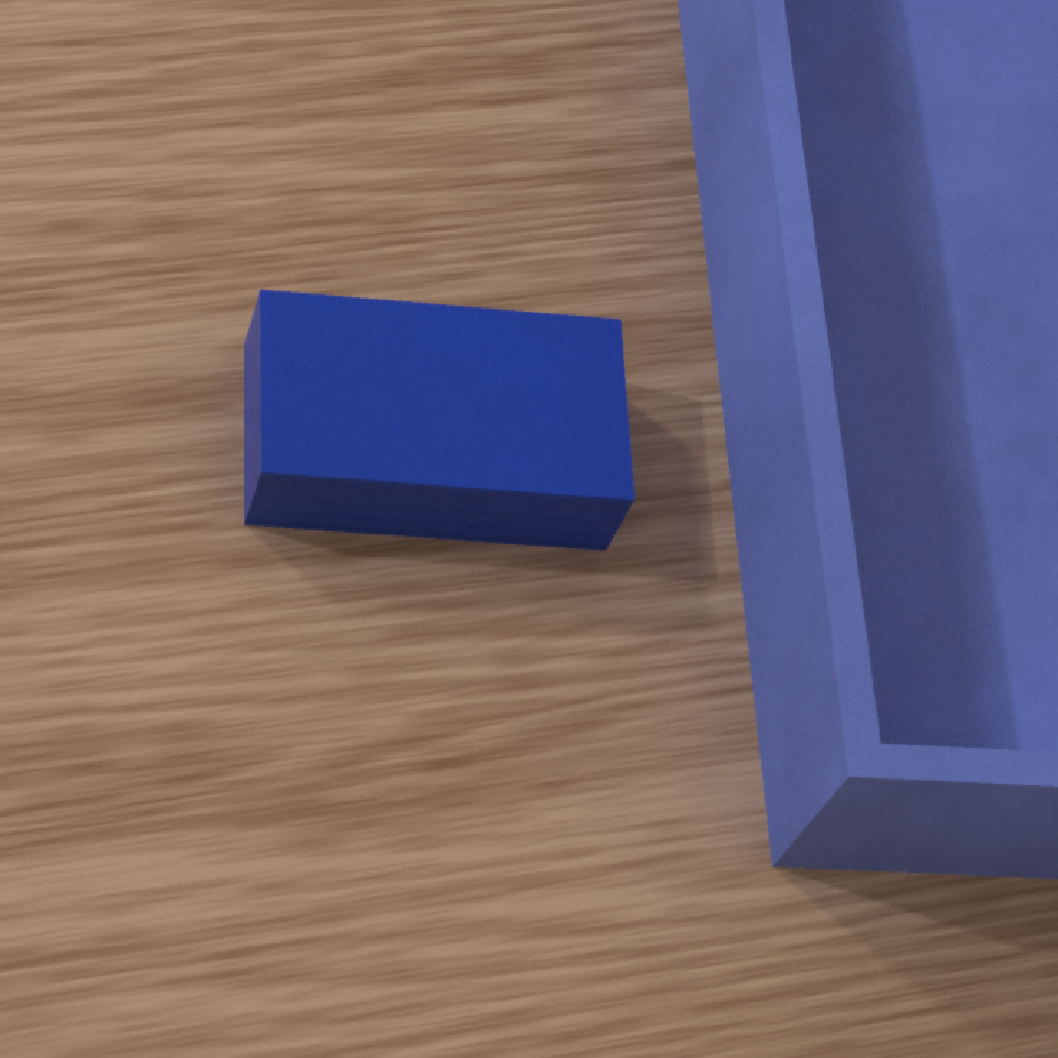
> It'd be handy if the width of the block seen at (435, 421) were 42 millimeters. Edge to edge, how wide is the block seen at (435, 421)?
47 millimeters.
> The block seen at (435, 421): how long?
77 millimeters.
